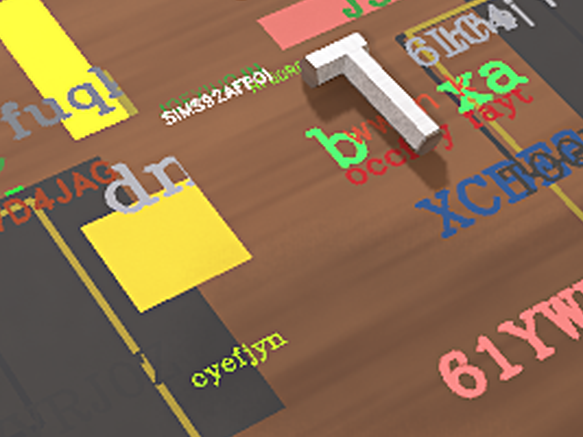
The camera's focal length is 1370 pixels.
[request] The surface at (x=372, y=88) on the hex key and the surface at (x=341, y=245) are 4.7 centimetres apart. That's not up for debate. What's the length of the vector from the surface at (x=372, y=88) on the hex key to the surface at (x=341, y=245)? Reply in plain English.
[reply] It comes to 4.7 centimetres.
